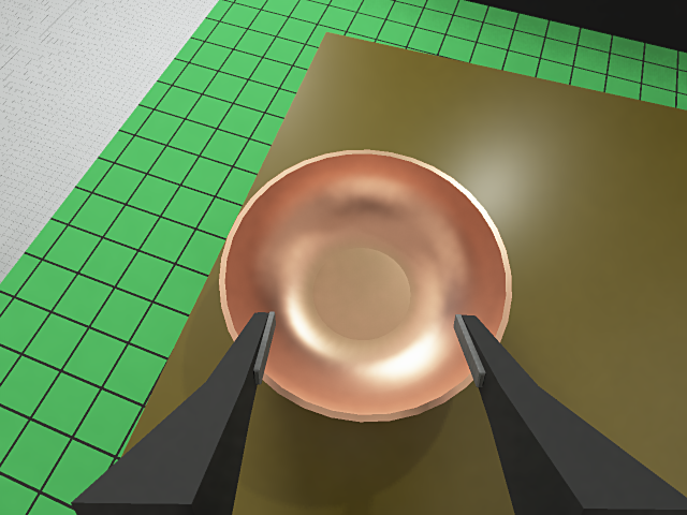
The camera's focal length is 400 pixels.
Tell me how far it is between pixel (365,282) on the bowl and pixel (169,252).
0.13 m

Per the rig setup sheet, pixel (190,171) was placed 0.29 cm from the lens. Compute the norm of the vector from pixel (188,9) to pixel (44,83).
0.594 m

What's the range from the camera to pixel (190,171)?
0.29 cm can't be right. It looks like about 0.292 m.

